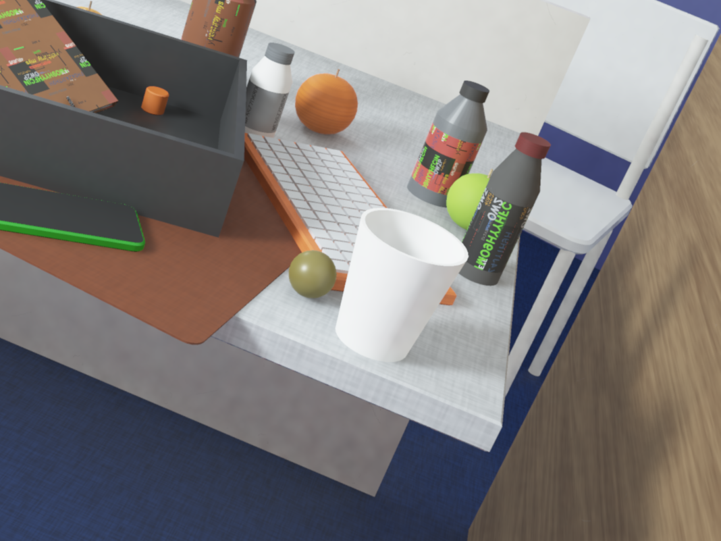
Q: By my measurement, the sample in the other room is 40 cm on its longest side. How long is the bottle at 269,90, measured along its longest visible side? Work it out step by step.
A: Depth ≈ 116.0 cm
Endpoints: (253, 133), (282, 44)
Size in the image = √((282 − 253)² + (133 − 44)²) = 94 px
Focal length ≈ 1080 px
Physical size = depth × size in the image ÷ focal length = 116.0 × 94 ÷ 1080 = 10.1 cm
